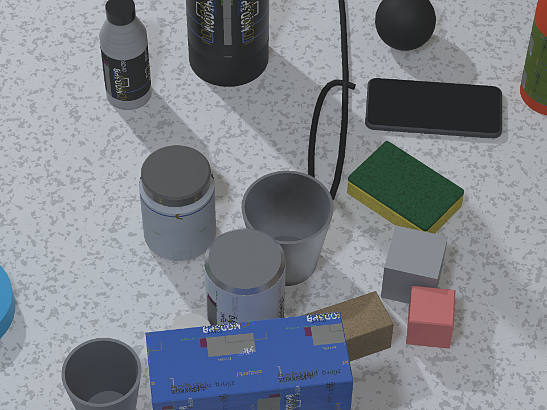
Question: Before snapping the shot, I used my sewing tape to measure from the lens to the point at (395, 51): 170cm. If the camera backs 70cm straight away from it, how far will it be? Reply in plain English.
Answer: That would be 240cm.

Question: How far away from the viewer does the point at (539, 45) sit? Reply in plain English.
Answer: The camera is 157.9cm from the point at (539, 45).

